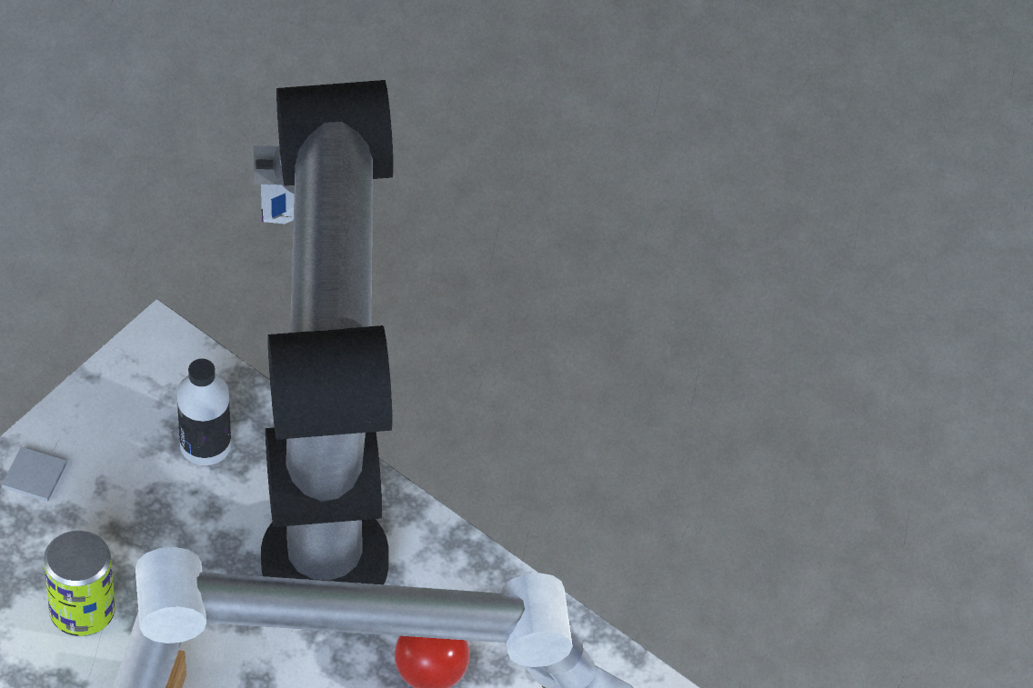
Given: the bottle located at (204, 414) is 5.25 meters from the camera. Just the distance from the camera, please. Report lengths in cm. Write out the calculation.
Distance ~ 525.0 cm (from the question)
No estimate is needed, so the answer is 525.0 cm.
